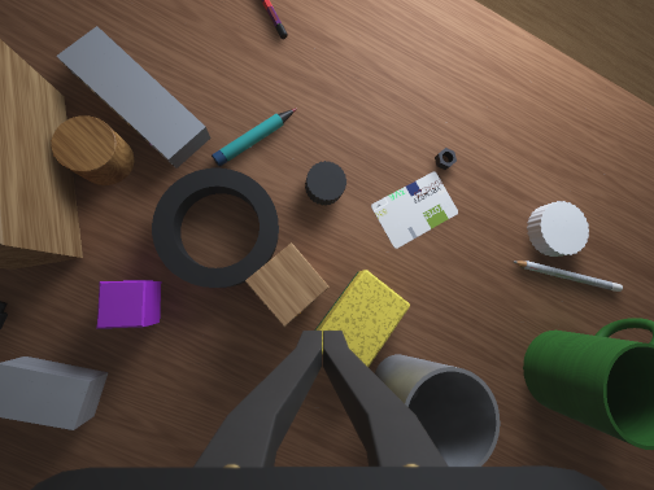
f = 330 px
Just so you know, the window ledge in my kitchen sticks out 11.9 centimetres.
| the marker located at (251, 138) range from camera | 32.7 centimetres. |
